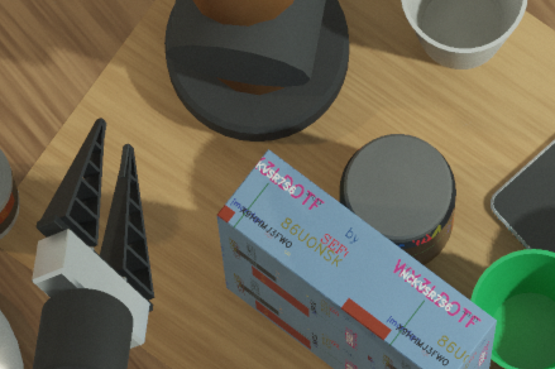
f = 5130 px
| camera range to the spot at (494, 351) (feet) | 11.8 |
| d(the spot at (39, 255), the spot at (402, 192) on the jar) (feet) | 1.3 |
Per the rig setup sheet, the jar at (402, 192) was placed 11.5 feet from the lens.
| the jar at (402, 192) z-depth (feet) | 11.5 |
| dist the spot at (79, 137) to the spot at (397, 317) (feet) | 1.3 |
